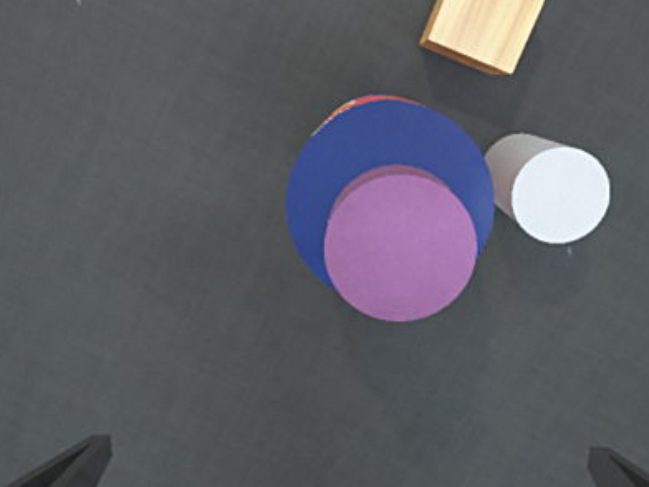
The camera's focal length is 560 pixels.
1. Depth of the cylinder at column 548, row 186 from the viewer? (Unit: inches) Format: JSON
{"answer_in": 7.1}
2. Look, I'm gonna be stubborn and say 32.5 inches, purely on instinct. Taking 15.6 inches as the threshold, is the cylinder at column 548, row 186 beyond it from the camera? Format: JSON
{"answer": false}
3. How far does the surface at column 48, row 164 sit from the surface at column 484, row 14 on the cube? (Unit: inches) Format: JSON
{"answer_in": 7.3}
